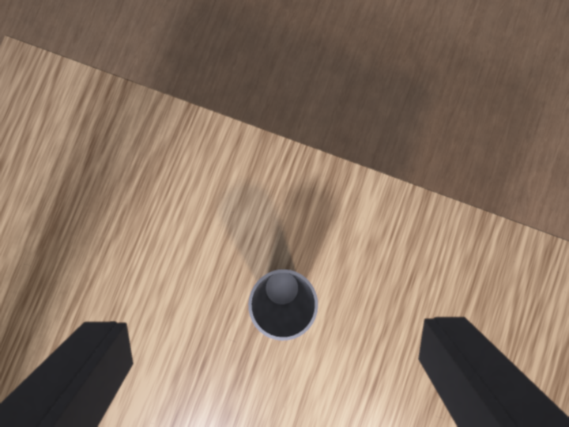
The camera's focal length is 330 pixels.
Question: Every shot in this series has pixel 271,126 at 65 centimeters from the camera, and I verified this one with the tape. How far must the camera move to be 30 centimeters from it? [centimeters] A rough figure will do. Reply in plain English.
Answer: That comes to 35 centimeters.

